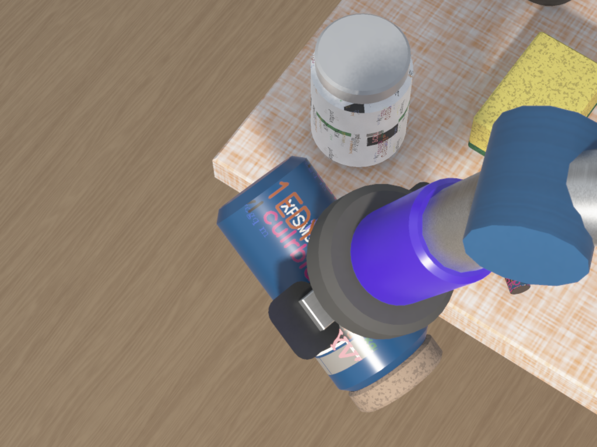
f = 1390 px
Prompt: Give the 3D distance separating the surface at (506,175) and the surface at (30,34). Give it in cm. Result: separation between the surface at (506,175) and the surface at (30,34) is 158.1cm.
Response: 158.1cm

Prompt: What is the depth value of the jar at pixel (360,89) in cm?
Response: 87.4cm

